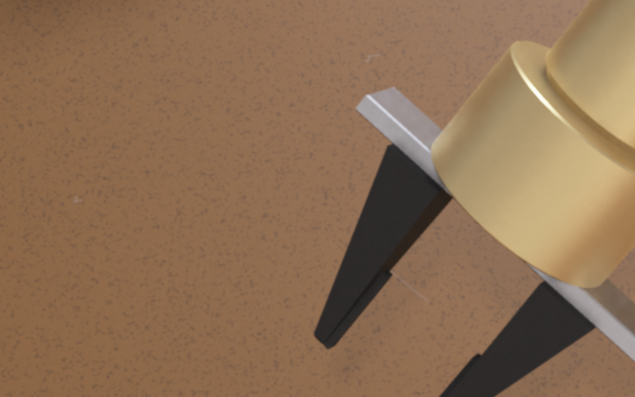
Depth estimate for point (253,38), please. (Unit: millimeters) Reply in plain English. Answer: Close to 893 mm.
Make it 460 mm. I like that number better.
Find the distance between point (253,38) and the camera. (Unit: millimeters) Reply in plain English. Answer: About 893 mm from the camera.
